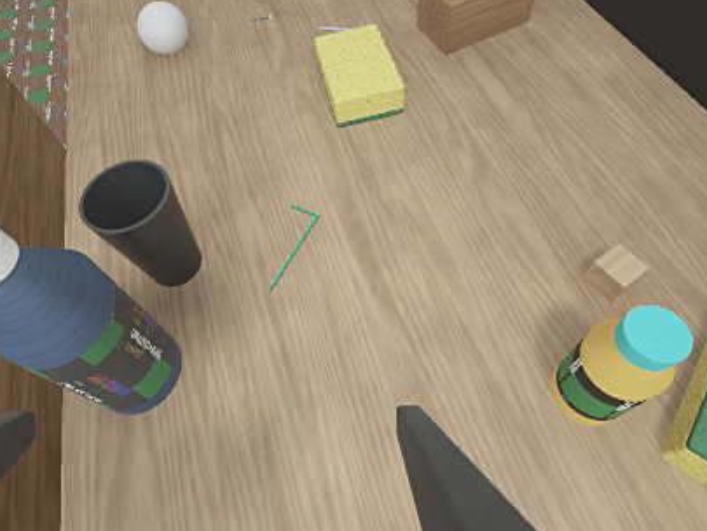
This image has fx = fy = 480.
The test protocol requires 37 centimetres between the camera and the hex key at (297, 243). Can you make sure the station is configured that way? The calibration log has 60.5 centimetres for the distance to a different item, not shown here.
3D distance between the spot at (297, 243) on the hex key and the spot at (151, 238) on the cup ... 12.4 centimetres
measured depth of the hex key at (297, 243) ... 40.8 centimetres
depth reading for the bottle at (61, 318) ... 23.8 centimetres
